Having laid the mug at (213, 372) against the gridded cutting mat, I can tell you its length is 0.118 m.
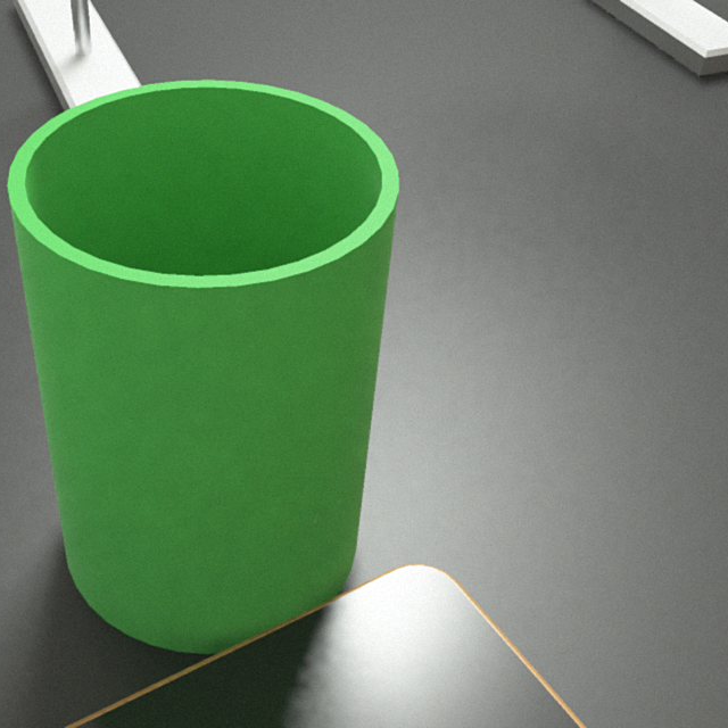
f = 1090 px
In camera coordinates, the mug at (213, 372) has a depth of 0.186 m.
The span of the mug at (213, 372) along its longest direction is 0.118 m.
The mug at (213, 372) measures 0.067 m across.
